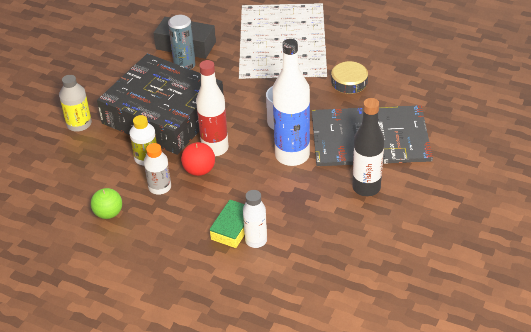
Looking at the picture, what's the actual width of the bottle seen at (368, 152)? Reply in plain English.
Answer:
Edge to edge, the bottle seen at (368, 152) spans 0.06 m.
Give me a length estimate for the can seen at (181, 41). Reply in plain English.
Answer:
Along its longest axis, the can seen at (181, 41) measures 0.13 m.
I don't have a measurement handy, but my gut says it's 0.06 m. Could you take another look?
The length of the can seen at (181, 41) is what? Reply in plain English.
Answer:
Along its longest axis, the can seen at (181, 41) measures 0.13 m.
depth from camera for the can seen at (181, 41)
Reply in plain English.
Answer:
Measured from the camera, the can seen at (181, 41) is 2.23 m away.
